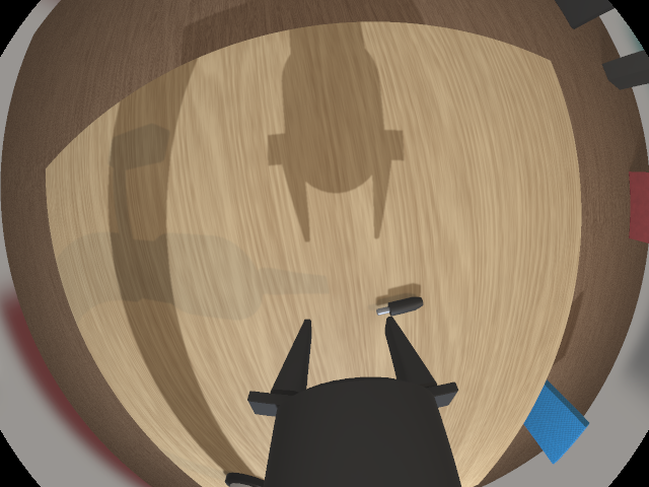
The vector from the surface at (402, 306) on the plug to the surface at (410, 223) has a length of 0.07 metres.
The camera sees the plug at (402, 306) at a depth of 0.18 metres.
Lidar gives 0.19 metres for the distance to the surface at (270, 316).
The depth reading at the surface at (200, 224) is 0.18 metres.
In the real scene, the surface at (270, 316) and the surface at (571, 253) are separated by 0.37 metres, point to point.
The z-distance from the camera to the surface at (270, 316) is 0.19 metres.
